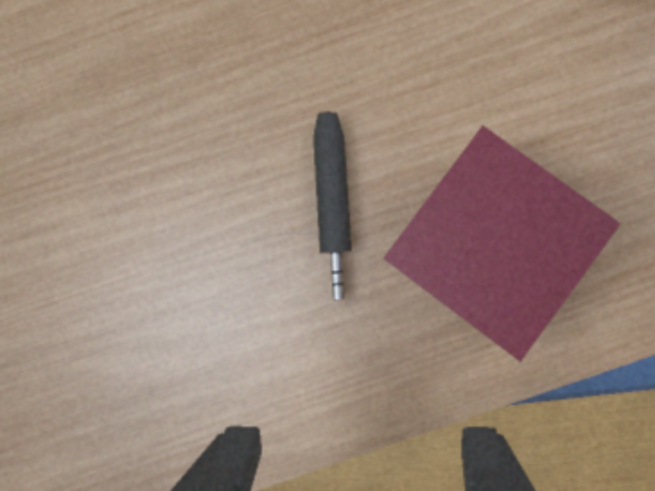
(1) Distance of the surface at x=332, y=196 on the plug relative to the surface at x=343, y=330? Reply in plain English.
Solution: 4 centimetres or so.
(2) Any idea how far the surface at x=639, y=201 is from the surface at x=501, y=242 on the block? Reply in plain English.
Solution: About 6.1 centimetres.
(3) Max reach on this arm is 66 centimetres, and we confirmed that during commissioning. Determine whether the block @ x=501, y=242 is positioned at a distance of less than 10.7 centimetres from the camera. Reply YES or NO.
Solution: NO
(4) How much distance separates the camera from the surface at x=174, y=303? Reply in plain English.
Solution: Its depth is about 20 centimetres.
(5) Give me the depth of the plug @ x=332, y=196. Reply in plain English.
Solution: Its depth is about 18.3 centimetres.
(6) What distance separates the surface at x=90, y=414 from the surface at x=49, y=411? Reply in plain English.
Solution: About 1.3 centimetres.
